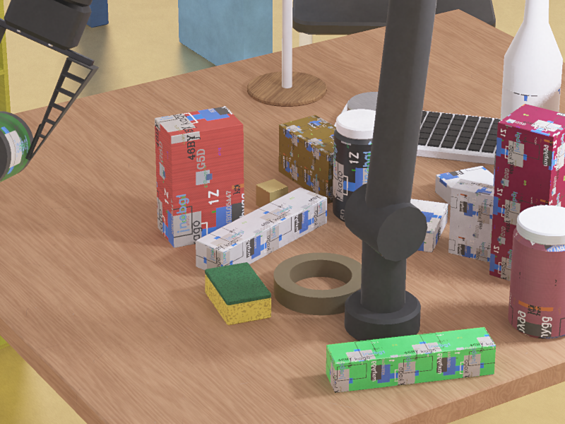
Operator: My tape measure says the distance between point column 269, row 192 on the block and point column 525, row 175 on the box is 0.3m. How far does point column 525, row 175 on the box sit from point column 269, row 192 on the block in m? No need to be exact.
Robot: 0.3m
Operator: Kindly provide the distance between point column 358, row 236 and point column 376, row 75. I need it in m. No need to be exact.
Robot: 0.6m
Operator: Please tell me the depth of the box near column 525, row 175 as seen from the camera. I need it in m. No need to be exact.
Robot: 1.8m
